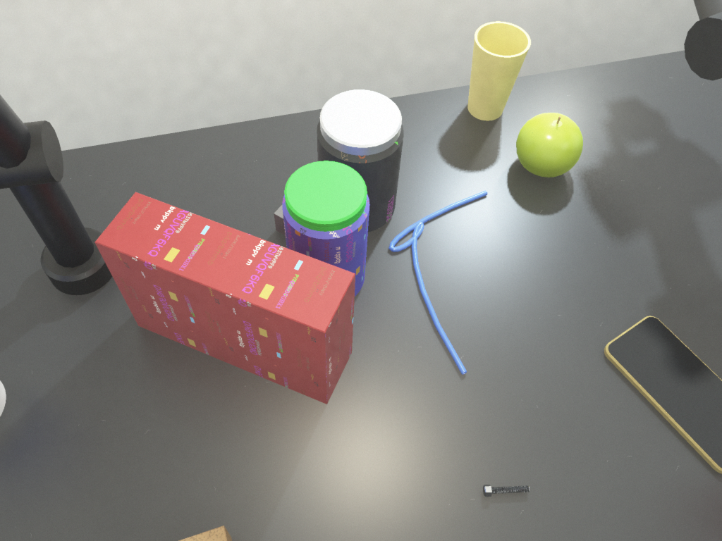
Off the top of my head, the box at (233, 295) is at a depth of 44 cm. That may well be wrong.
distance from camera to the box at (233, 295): 53.1 cm
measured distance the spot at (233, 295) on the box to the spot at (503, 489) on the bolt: 30 cm
